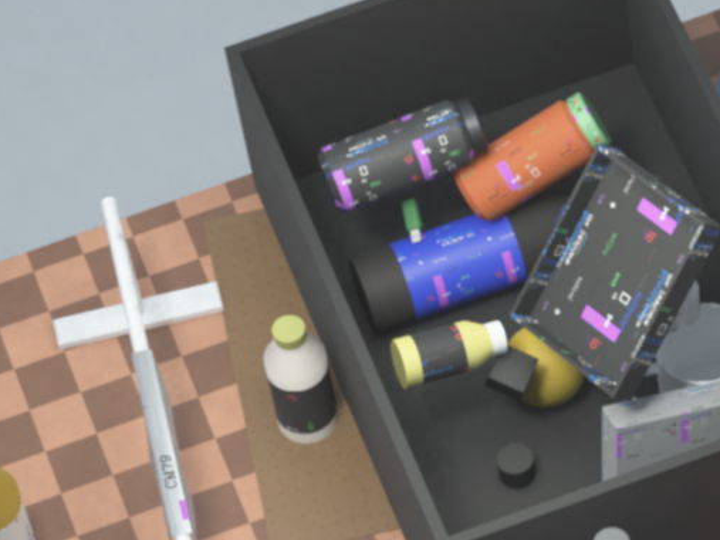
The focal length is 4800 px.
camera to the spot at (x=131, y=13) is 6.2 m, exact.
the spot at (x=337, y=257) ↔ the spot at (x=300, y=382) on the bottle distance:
0.24 m
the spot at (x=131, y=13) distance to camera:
6.2 m
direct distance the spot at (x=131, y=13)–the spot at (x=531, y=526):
1.95 m
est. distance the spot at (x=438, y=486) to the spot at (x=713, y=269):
0.37 m
